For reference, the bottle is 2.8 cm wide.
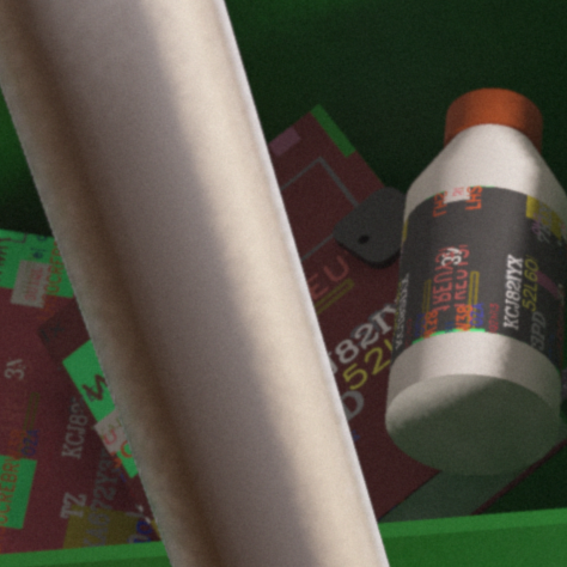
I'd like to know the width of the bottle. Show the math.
Physical span ≈ 2.8 cm, as given
Answer: 2.8 cm
